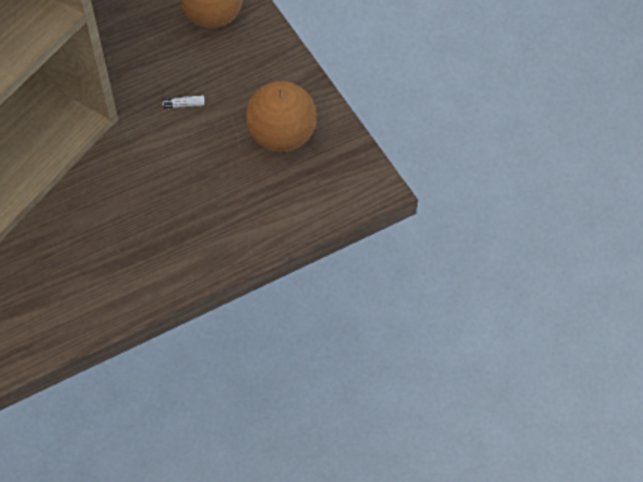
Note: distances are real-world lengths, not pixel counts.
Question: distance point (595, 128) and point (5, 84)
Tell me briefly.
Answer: About 1.604 m apart.

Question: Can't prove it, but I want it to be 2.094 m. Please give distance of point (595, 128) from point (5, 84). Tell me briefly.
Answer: About 1.604 m.

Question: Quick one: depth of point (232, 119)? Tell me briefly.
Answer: The depth is 1.27 m.

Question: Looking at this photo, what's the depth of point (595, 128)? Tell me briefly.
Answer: I'd estimate 2.434 m.

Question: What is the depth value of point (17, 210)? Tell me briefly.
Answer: Looks like 1.192 m.

